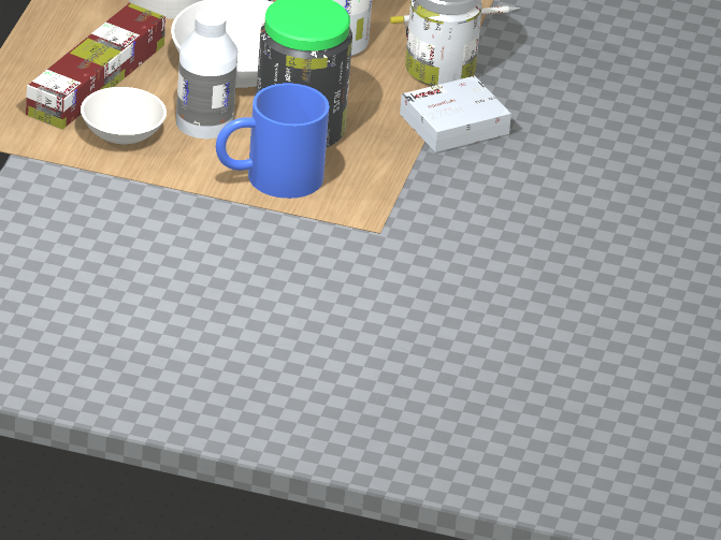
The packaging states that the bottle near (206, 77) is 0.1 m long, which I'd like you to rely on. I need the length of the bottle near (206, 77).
0.1 m
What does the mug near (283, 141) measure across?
0.08 m
